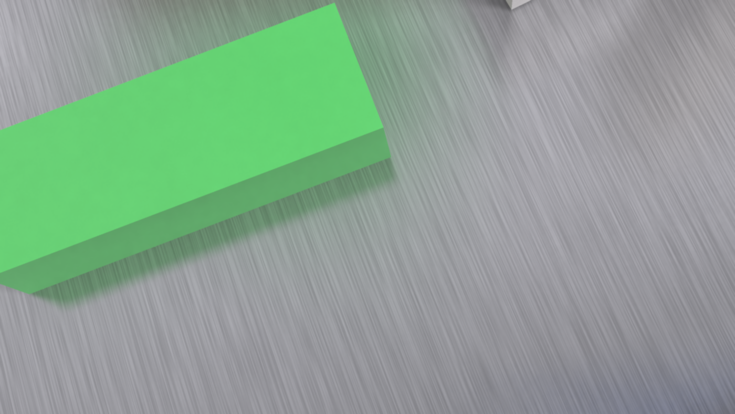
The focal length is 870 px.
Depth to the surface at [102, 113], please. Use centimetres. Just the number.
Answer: 29.1
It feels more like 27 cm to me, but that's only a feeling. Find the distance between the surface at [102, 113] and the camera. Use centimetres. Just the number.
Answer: 29.1
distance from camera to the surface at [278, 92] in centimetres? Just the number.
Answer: 28.6
